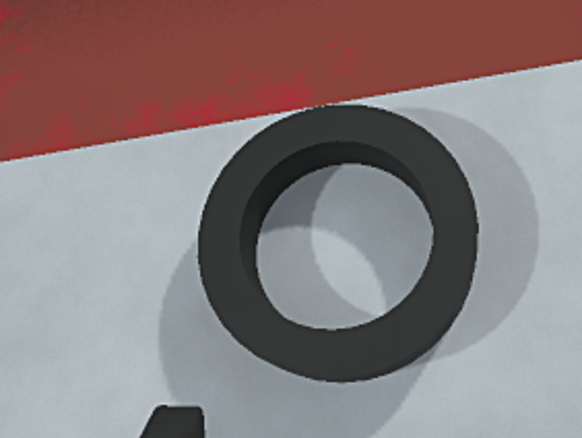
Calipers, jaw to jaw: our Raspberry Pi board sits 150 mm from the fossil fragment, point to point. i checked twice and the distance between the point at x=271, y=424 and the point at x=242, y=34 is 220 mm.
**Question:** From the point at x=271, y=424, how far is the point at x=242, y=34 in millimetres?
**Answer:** 220 mm

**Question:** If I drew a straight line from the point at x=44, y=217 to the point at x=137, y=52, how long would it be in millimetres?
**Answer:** 110 mm

